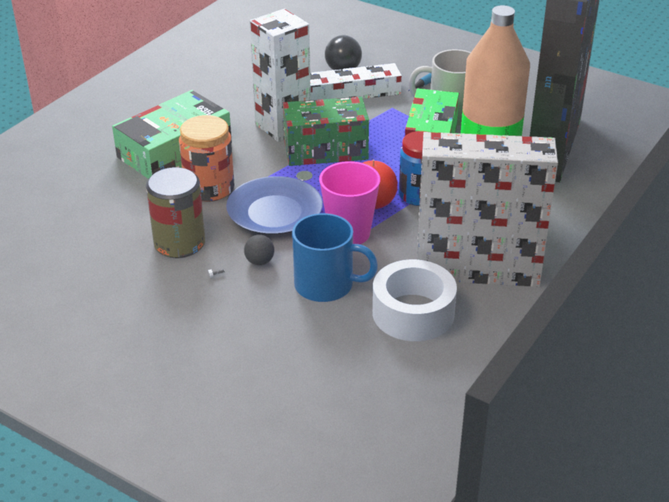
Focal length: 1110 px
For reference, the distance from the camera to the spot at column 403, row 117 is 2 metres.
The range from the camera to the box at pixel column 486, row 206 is 1.55 metres.
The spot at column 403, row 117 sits 2 metres from the camera.
